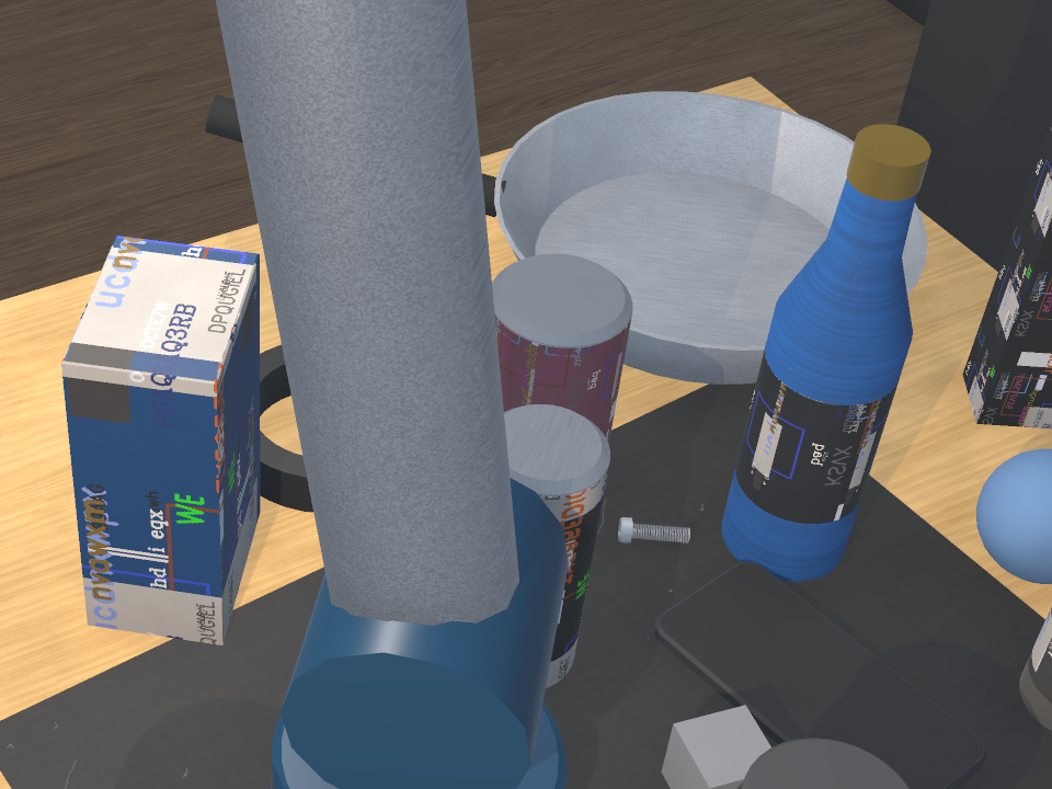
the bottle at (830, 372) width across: 6 cm.
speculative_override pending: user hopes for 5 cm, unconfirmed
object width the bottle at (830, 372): 6 cm.
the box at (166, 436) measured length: 18 cm.
